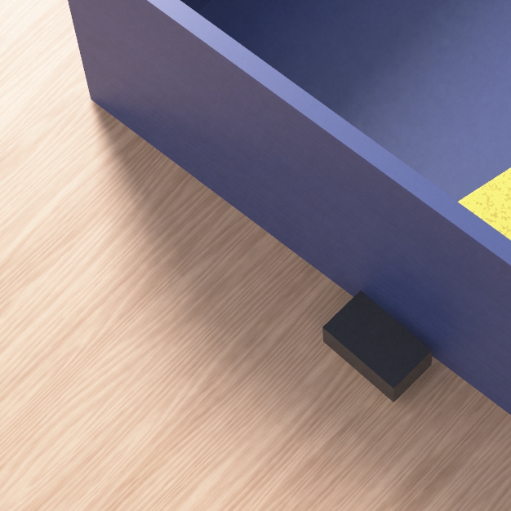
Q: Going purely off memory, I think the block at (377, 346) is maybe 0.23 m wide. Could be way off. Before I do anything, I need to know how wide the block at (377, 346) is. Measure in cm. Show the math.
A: Distance from the camera ≈ 126.0 cm
Endpoints: (356, 369), (397, 321)
Span in the image = √((397 - 356)² + (369 - 321)²) = 63 px
Focal length ≈ 2400 px
Actual span = distance from the camera · span in the image / focal length = 126.0 · 63 / 2400 = 3.3 cm
